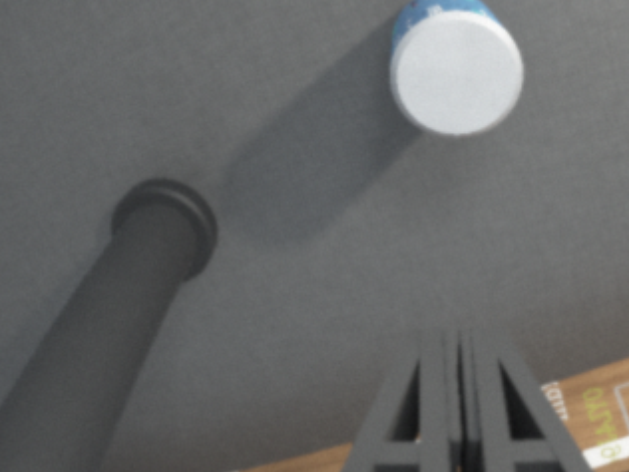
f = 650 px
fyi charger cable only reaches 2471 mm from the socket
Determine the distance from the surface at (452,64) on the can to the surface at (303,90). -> I'd say 155 mm.
